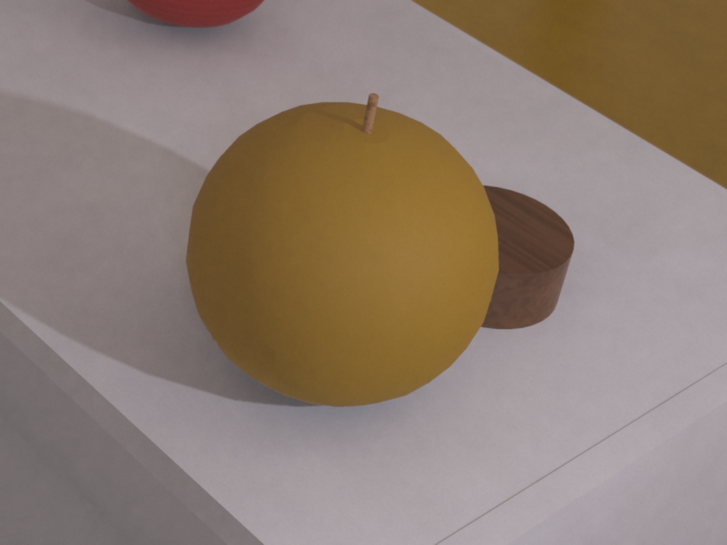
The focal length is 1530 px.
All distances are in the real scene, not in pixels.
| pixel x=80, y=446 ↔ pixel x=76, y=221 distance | 14.2 centimetres |
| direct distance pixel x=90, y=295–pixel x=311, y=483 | 9.2 centimetres |
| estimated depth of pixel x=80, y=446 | 57.8 centimetres |
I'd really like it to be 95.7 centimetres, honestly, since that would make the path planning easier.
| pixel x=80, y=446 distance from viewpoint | 57.8 centimetres |
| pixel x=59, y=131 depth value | 50.2 centimetres |
